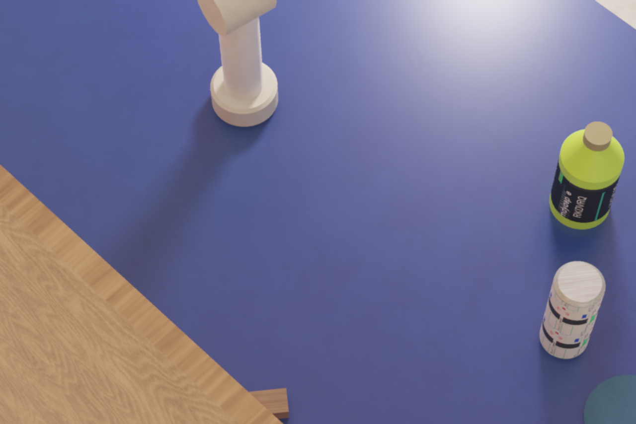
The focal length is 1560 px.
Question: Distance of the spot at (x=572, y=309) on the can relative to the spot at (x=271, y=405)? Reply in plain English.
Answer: 0.33 m

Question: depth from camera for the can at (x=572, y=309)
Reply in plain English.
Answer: 1.59 m, roughly.

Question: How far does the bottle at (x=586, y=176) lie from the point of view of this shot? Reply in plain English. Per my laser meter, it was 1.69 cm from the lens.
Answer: Roughly 1.69 m. The 1.69 cm figure must have the wrong number or unit.

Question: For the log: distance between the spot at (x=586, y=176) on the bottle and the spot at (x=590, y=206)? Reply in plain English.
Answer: Somewhere around 0.06 m.

